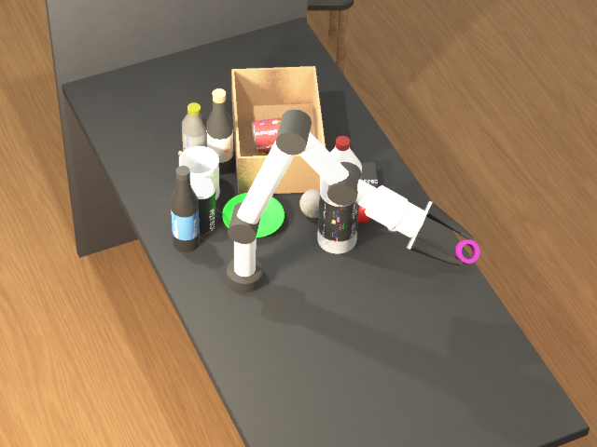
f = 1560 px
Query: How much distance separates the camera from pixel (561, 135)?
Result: 469 cm
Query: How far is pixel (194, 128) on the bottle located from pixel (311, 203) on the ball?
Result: 32 cm
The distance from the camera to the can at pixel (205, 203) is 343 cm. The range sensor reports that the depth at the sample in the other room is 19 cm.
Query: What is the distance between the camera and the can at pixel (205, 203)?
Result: 343 cm
